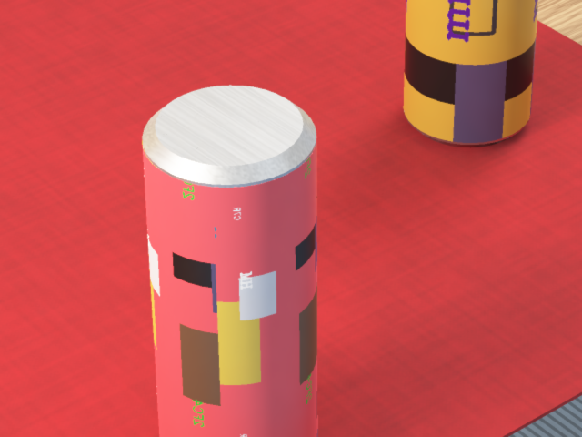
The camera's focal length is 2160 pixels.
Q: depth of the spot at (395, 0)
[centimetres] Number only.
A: 98.6
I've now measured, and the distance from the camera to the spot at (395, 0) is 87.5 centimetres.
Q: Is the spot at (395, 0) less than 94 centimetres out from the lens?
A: Yes.
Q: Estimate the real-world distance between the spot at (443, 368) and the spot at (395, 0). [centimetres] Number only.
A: 23.5
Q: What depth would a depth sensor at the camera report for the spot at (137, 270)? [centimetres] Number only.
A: 72.7
